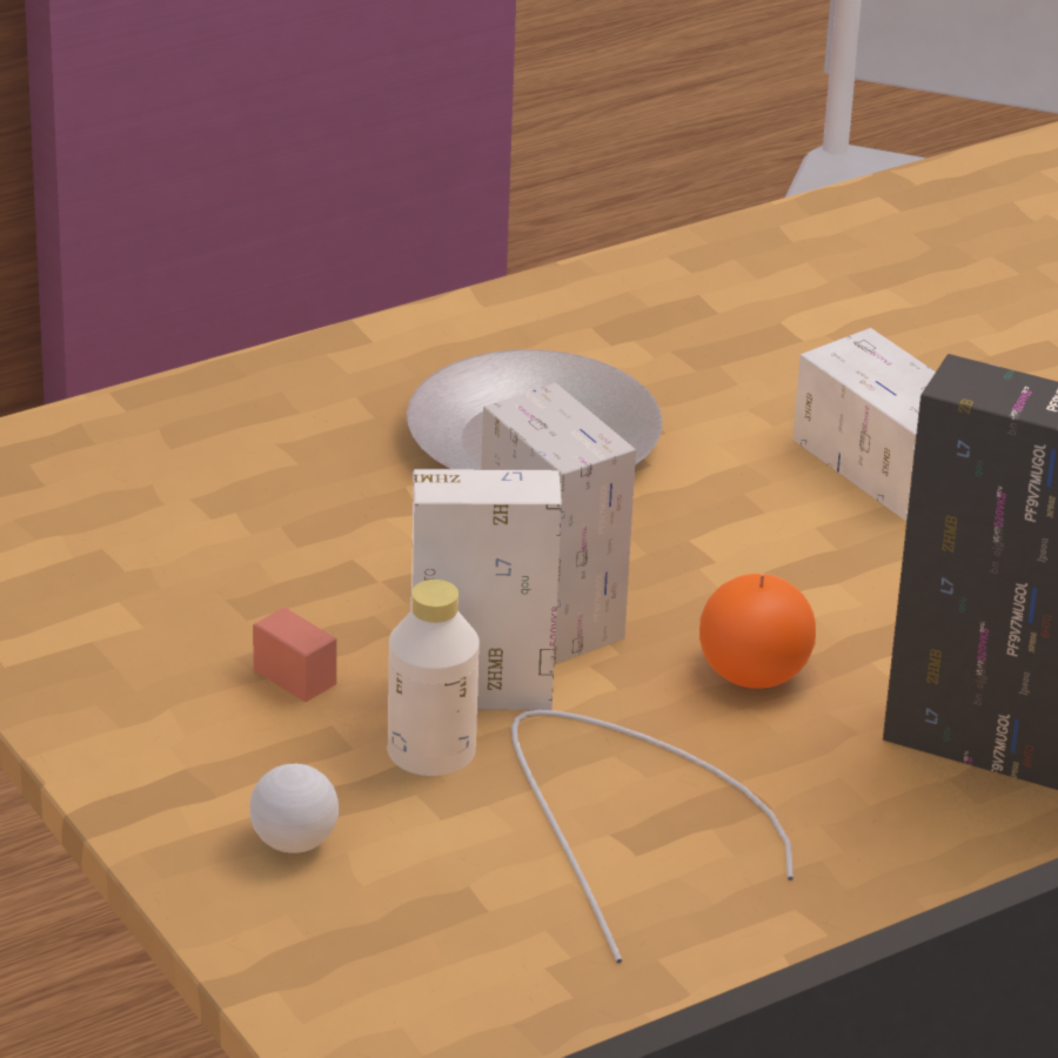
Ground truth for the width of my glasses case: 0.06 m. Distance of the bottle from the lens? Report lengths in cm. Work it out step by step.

Actual size ~ 5.8 cm
Edge pixels: (388, 676), (477, 678)
Size in pixels = sqrt((477 - 388)**2 + (678 - 676)**2) = 89 px
Focal length ~ 3720 px
Depth = focal length * actual size / size in pixels = 3720 * 5.8 / 89 = 242.4 cm
